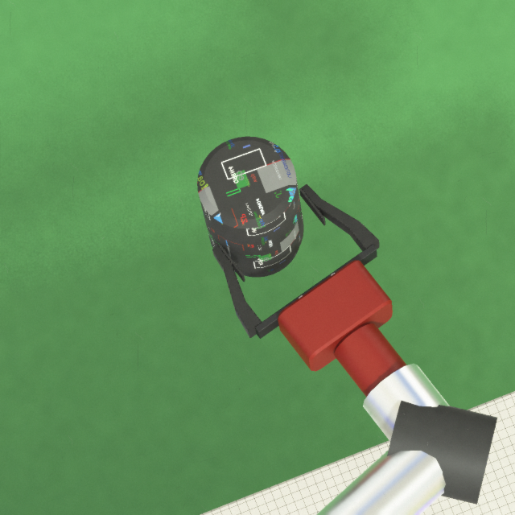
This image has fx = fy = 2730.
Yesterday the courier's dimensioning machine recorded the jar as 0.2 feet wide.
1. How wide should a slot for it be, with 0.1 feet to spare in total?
0.3 feet
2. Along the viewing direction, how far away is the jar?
5.5 feet
